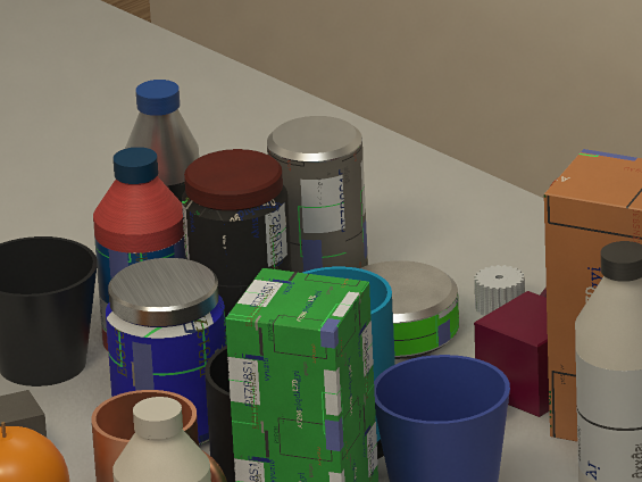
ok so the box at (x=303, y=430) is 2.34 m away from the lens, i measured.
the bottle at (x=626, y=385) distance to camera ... 2.41 m
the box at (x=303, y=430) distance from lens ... 2.34 m
